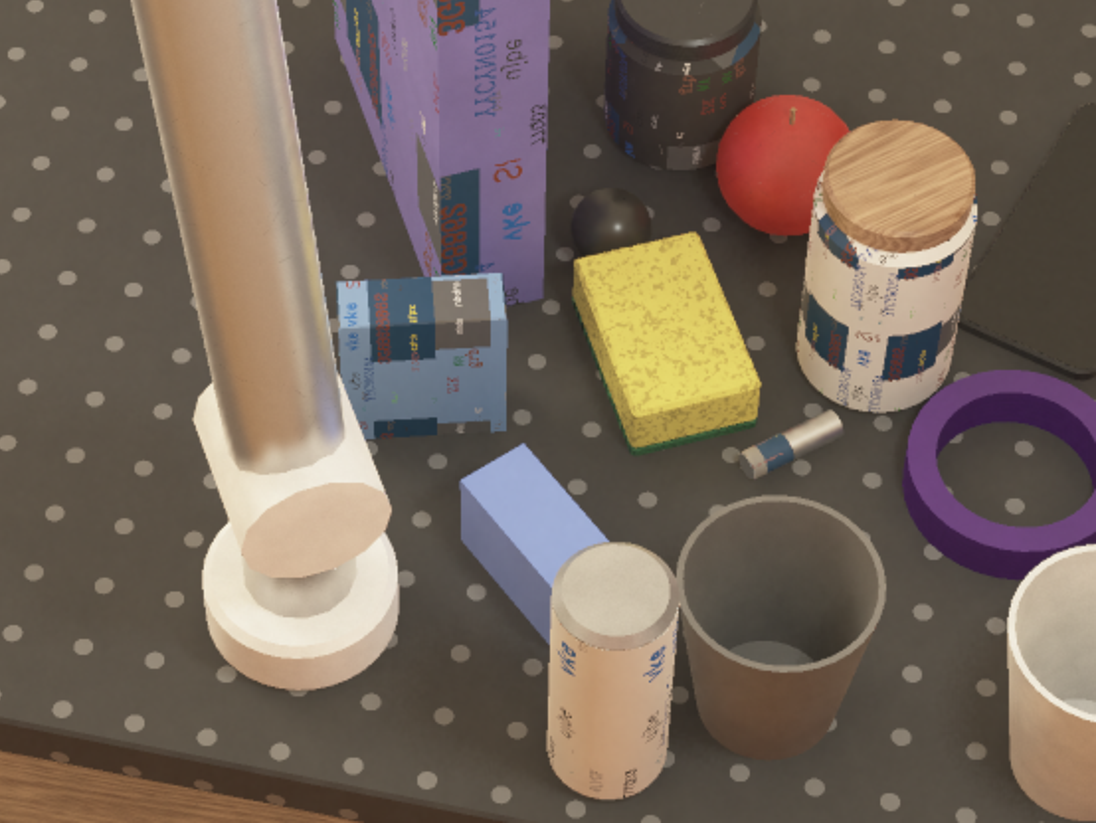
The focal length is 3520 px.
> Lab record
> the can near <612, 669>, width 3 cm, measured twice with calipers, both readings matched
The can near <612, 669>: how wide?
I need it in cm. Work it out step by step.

Physical size ≈ 3.0 cm (given)
So the width is 3.0 cm.
